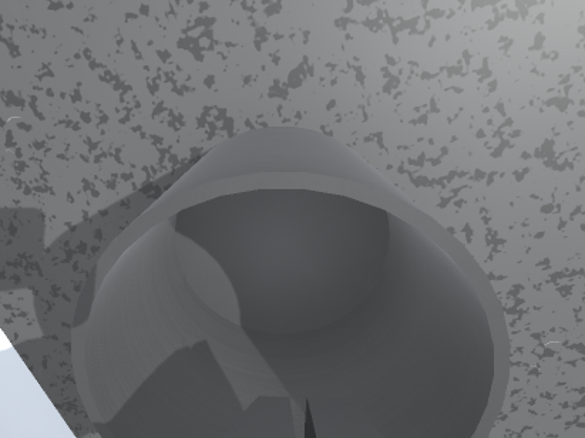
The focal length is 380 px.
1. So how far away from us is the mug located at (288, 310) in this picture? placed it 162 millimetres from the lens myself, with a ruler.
162 millimetres
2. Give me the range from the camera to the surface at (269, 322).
164 millimetres
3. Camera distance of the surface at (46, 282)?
158 millimetres
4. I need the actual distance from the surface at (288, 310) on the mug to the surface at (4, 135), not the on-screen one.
134 millimetres
